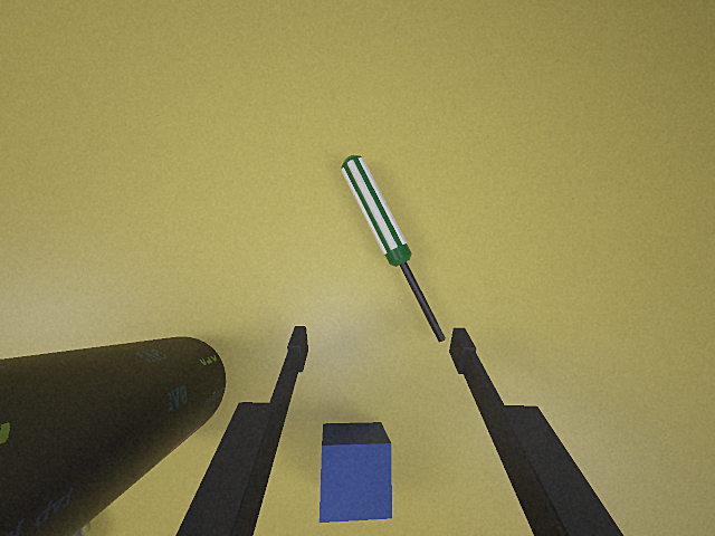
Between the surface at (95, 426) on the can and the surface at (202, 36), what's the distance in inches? 9.8 inches
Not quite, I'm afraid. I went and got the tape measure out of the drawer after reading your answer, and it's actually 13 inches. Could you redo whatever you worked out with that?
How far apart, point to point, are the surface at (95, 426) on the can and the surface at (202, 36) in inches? 13 inches
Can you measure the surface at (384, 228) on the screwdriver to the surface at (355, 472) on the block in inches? 6.8 inches
